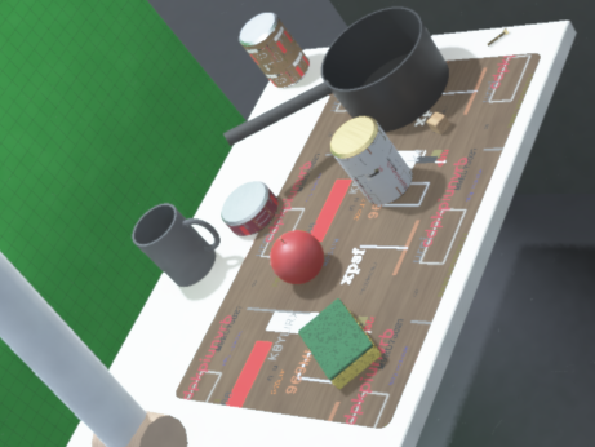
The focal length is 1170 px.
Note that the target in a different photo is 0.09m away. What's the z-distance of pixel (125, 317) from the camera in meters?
2.05
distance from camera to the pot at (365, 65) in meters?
1.81
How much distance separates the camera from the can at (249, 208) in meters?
1.72
